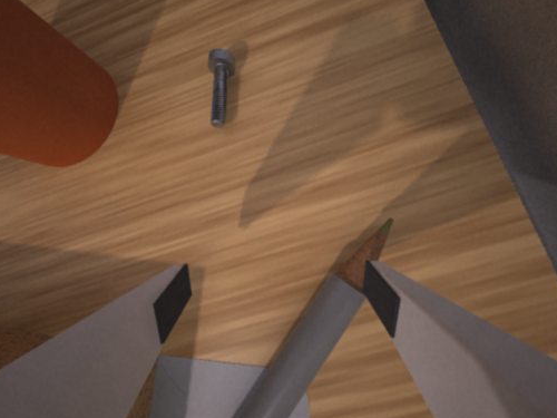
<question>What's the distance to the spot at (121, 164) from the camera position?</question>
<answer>Approx. 13.2 cm</answer>
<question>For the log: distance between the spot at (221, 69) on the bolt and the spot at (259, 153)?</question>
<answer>Approx. 5 cm</answer>
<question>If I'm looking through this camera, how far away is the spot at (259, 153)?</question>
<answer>Approx. 12.1 cm</answer>
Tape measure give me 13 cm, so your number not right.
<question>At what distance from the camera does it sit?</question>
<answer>13 cm</answer>
